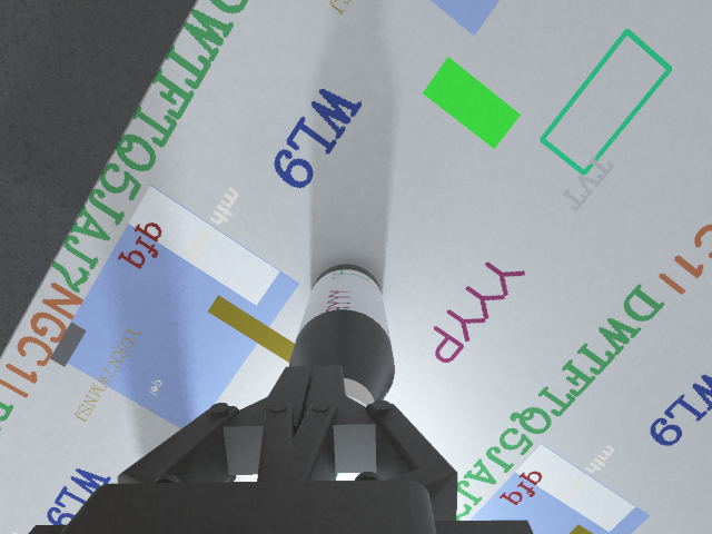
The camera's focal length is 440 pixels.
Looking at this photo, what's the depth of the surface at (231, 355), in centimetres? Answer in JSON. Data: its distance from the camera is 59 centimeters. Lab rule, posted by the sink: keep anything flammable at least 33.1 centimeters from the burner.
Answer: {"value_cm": 59}
